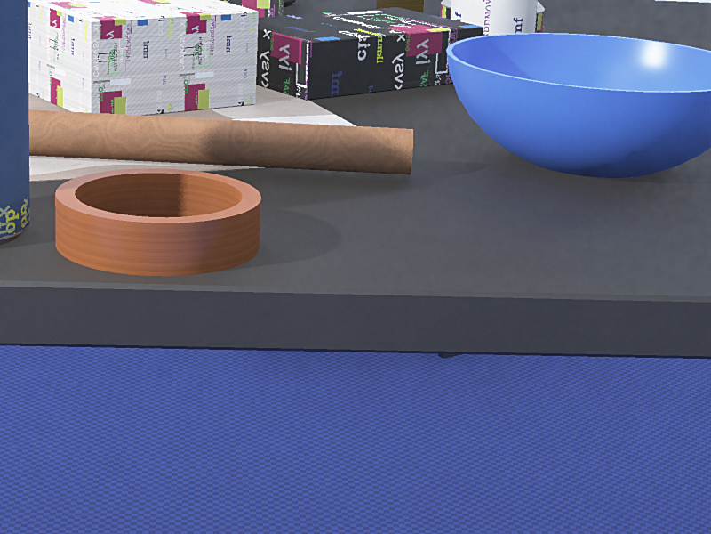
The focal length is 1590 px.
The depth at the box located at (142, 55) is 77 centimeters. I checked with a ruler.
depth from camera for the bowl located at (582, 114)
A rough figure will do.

67 centimeters

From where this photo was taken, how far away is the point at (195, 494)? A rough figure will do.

172 centimeters

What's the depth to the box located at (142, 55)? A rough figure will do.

77 centimeters

